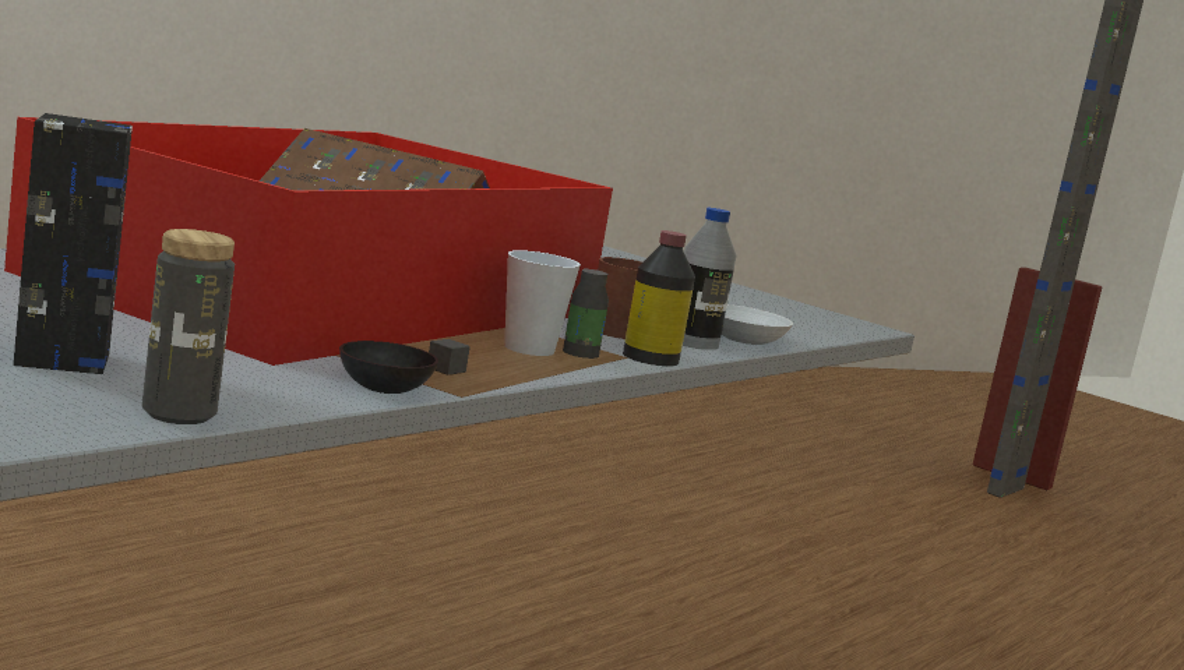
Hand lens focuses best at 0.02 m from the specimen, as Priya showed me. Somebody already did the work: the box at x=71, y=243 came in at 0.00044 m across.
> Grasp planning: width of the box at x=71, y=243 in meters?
About 0.08 m, going by the photo. Is 0.00044 m a typo?
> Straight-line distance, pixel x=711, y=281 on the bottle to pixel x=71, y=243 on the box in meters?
They're about 0.81 m apart.
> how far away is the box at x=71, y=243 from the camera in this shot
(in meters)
About 1.2 m.
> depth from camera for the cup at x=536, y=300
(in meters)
About 1.56 m.
